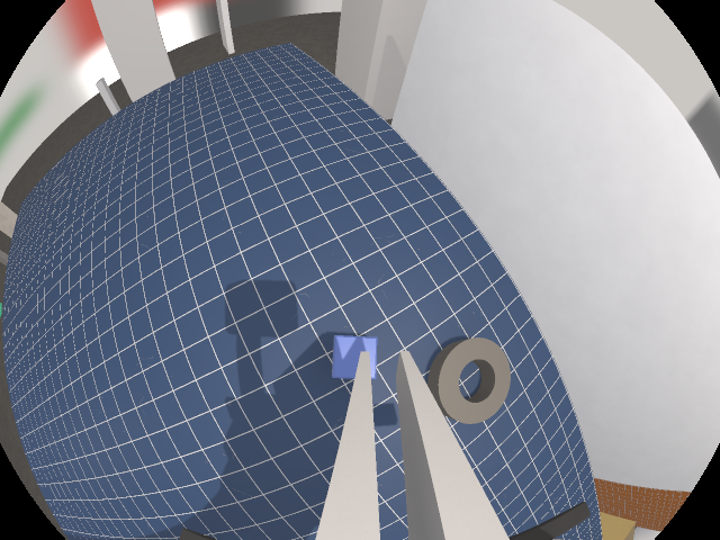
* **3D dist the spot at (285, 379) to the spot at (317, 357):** 1.1 inches
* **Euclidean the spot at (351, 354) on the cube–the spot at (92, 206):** 14 inches
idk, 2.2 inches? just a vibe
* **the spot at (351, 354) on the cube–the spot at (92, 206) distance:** 14 inches
